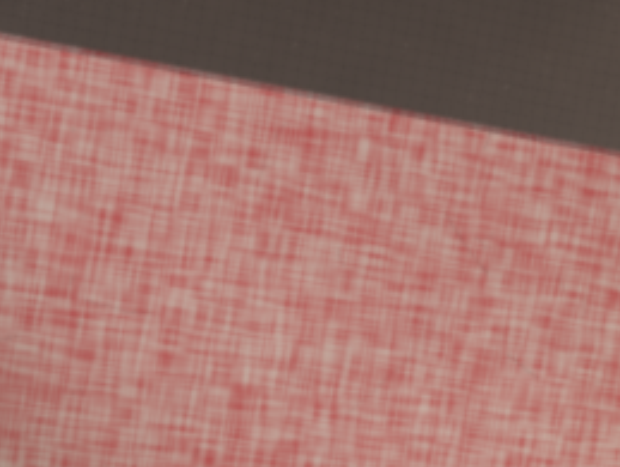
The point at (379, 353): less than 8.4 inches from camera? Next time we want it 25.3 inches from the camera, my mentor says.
nope
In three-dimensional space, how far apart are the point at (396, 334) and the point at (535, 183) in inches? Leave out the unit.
2.3
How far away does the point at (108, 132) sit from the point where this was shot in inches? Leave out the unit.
10.9
